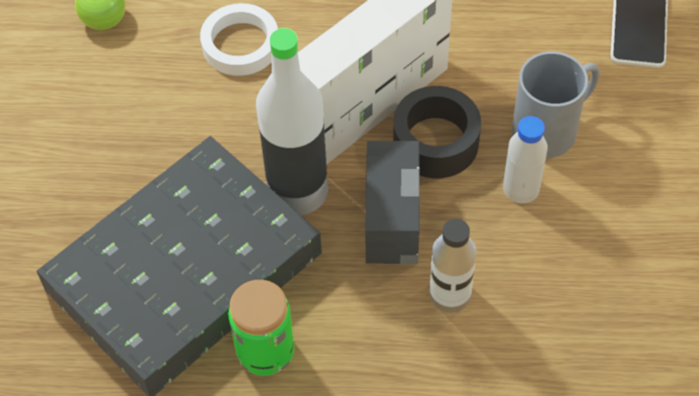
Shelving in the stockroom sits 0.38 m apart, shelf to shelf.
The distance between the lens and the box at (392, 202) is 1.6 m.
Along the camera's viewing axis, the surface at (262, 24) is 1.83 m out.
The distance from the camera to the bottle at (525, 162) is 1.61 m.
